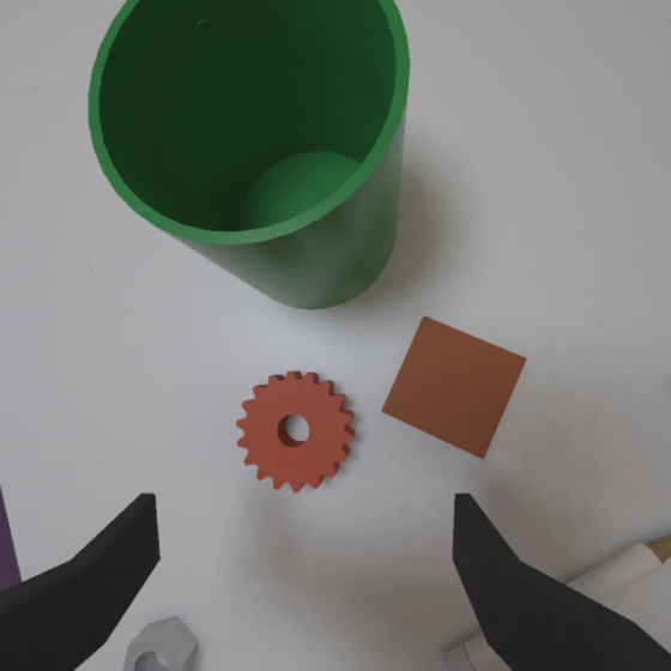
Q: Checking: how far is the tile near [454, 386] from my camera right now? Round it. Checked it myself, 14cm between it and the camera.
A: 14cm
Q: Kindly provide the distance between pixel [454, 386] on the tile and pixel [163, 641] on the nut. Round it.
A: approximately 14cm
